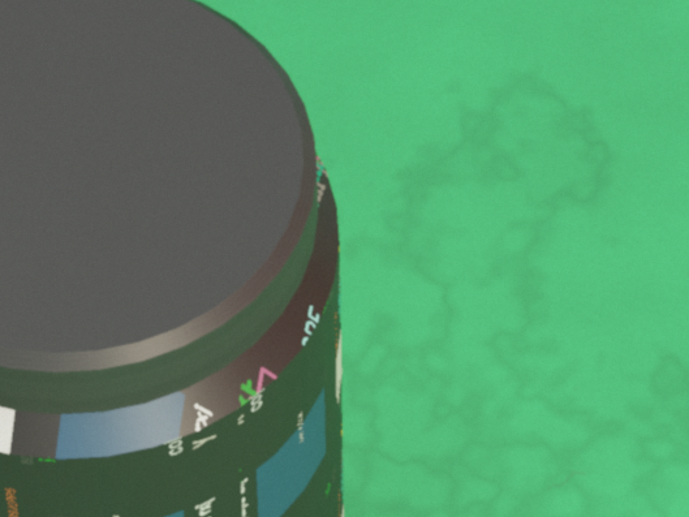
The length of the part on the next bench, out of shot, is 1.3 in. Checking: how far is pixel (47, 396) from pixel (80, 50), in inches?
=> 2.3
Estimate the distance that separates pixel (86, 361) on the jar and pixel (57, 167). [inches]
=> 1.4
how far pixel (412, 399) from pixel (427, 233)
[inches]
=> 1.4
